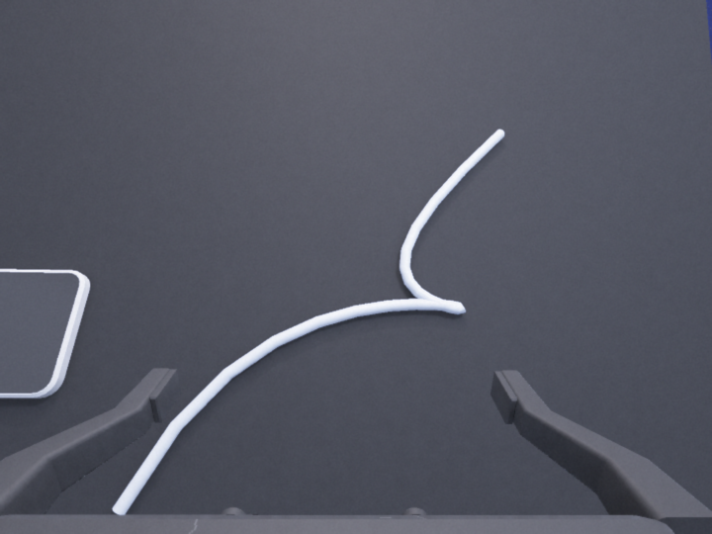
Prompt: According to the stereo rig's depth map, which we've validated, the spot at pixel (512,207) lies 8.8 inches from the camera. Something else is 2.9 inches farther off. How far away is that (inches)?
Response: 11.7 inches

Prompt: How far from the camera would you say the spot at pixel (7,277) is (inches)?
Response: 7.3 inches

